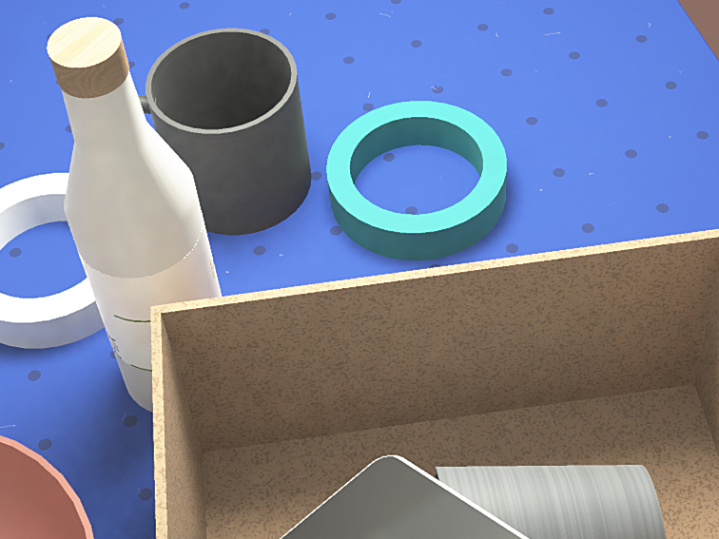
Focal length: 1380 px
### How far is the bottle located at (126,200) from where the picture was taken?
about 60 cm

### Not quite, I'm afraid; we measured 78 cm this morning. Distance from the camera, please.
78 cm

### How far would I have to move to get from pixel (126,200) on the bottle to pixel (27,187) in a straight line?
about 28 cm

